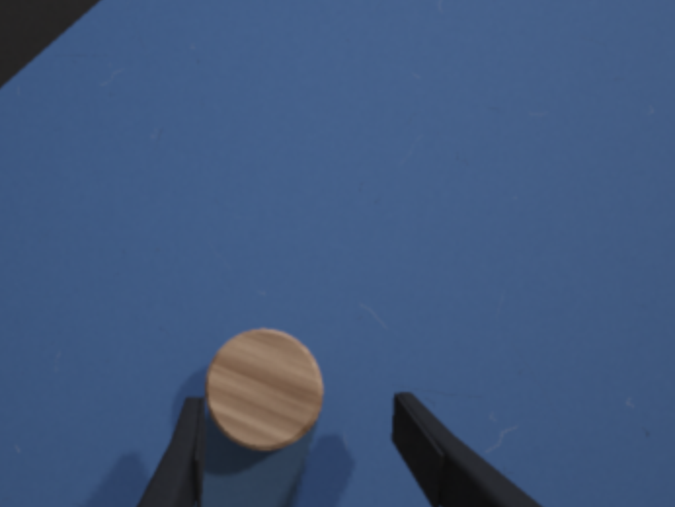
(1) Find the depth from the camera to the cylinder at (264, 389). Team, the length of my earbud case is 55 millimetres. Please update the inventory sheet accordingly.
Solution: roughly 160 millimetres
